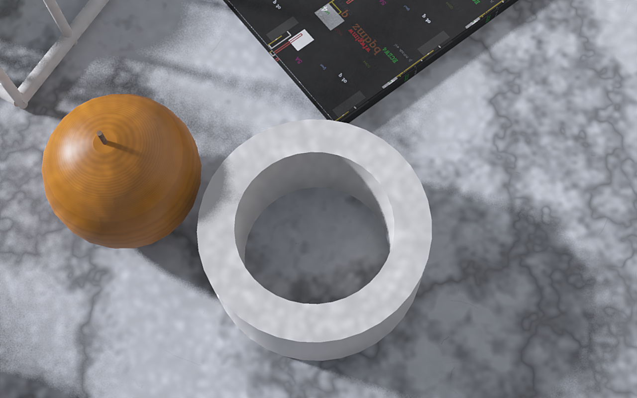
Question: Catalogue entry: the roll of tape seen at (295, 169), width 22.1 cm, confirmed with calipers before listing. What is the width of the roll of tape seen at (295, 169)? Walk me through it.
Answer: Real size ≈ 22.1 cm (given)
So the width is 22.1 cm.
